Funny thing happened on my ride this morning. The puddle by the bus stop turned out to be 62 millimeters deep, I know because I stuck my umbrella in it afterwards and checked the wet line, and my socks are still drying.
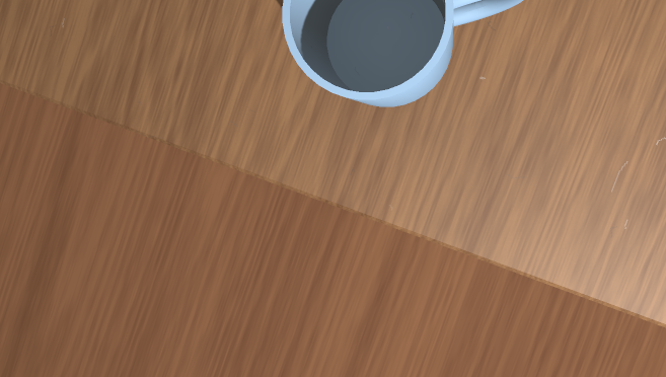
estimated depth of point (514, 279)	1093 millimeters.
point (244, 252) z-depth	1142 millimeters.
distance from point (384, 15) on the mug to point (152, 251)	810 millimeters.
